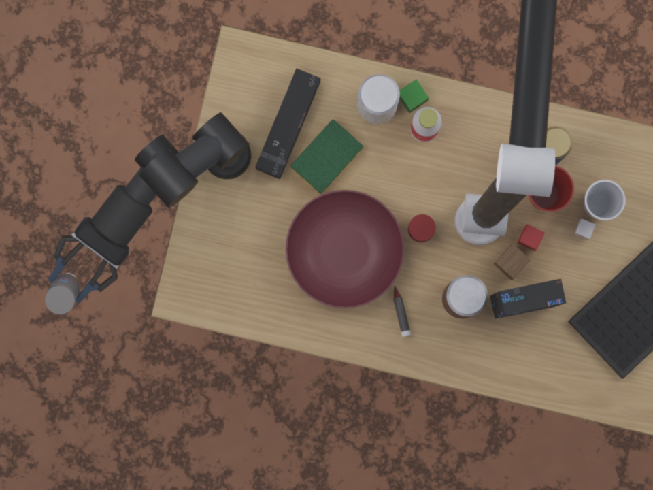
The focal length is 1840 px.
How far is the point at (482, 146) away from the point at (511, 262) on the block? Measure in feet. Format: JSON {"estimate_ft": 0.7}
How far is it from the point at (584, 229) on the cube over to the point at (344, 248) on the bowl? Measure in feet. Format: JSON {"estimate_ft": 1.3}
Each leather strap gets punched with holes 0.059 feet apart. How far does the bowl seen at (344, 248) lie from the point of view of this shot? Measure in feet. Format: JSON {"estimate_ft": 10}
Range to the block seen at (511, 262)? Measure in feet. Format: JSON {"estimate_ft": 9.9}
